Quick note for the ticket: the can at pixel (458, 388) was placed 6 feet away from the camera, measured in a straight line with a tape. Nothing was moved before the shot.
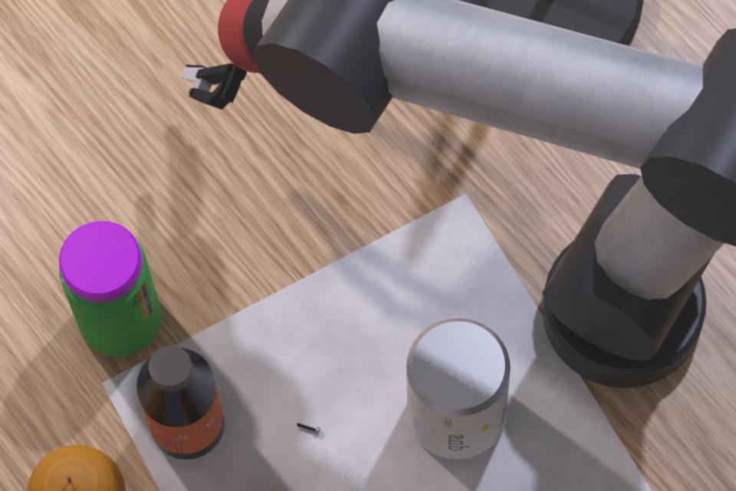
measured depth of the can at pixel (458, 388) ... 6 feet
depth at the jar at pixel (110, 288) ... 6 feet
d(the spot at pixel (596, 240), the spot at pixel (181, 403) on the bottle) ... 1 foot
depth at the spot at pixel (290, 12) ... 5 feet
